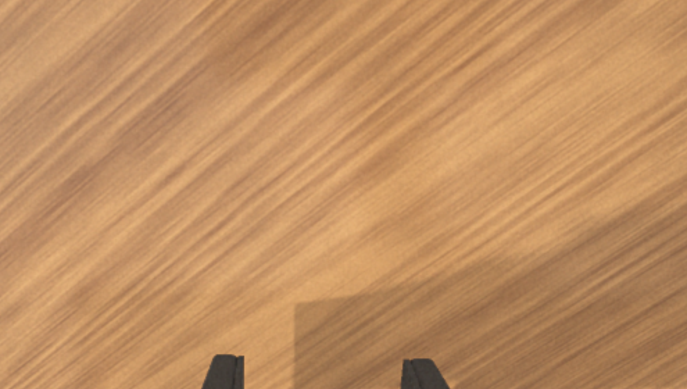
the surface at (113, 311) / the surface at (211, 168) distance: 4.1 centimetres.
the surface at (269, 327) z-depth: 13.6 centimetres.
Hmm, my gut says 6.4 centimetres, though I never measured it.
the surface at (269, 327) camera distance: 13.6 centimetres.
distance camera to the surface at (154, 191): 12.4 centimetres.
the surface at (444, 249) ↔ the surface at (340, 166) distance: 2.9 centimetres.
